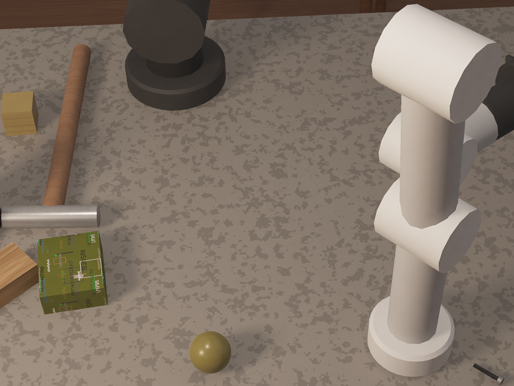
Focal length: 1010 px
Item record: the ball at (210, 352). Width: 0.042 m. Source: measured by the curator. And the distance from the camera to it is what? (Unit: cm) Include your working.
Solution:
Real size ≈ 4.2 cm (as stated)
Opposite edges: (189, 352), (231, 352)
Size in pixels = 231 - 189 = 42 px
Distance from the camera = focal length · real size / size in pixels = 1010 · 4.2 / 42 = 101.0 cm
